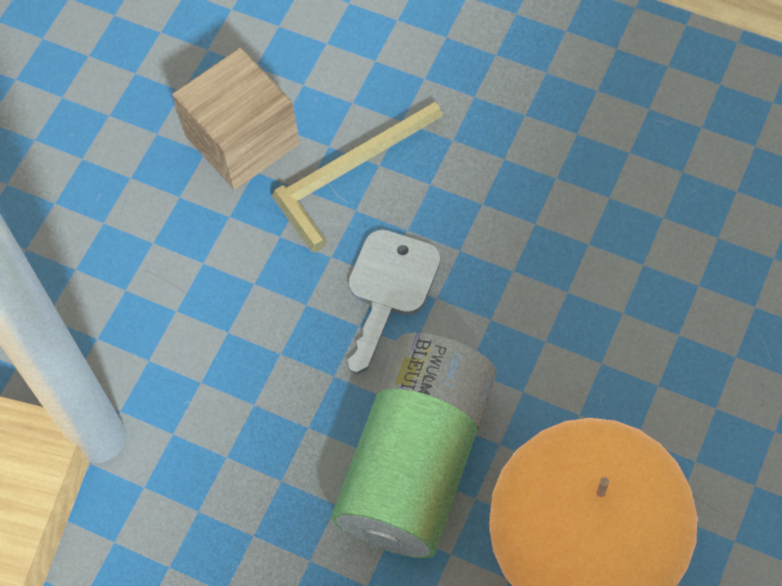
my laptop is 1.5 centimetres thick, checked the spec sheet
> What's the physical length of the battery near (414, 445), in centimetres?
6.6
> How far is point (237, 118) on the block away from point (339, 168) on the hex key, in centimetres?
4.1
